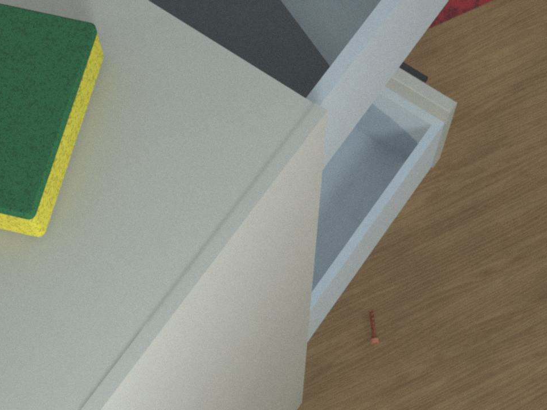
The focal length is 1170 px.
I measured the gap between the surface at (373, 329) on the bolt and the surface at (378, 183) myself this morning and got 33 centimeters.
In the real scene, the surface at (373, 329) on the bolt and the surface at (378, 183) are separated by 33 centimeters, point to point.
